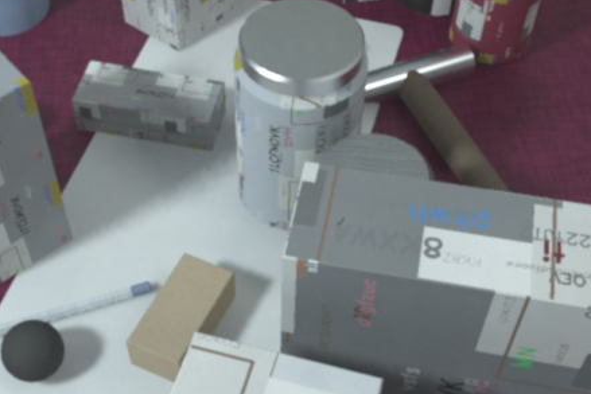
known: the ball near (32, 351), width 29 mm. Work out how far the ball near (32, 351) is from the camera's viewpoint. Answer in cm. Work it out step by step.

Actual size = 2.9 cm (from the question)
Edge pixels: (0, 350), (63, 350)
Size in the image = 63 − 0 = 63 px
Focal length ≈ 960 px
Distance from the camera = focal length × actual size / size in the image = 960 × 2.9 / 63 = 44.2 cm
